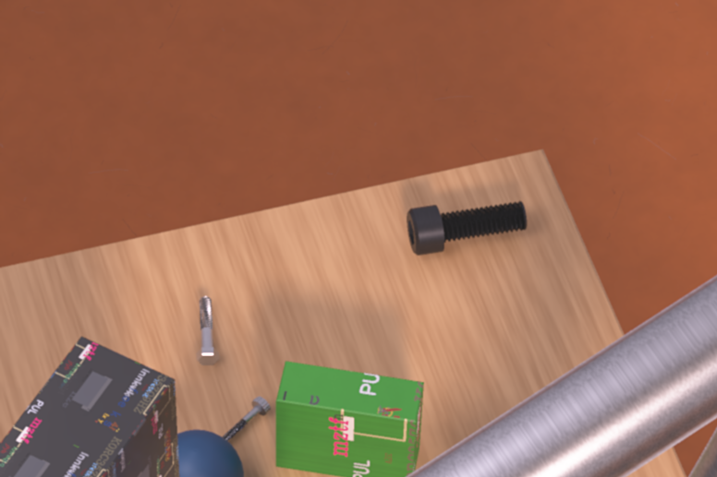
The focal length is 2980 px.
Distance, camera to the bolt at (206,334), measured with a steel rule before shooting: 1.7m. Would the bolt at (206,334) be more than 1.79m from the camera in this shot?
no
